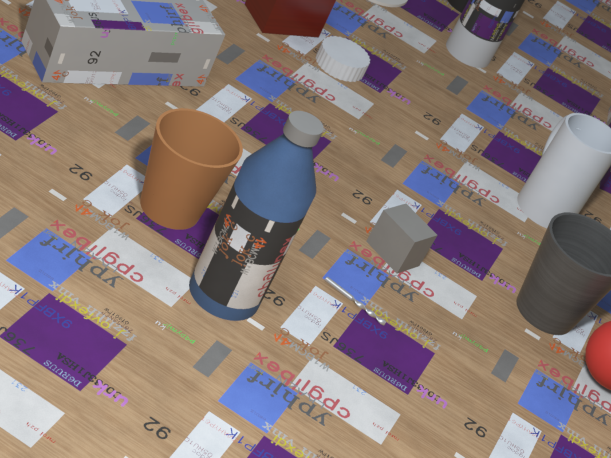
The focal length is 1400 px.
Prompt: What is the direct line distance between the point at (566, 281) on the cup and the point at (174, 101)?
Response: ~434mm

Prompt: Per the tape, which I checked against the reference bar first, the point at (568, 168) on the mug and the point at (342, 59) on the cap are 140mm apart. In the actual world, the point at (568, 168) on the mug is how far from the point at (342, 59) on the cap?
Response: 140mm

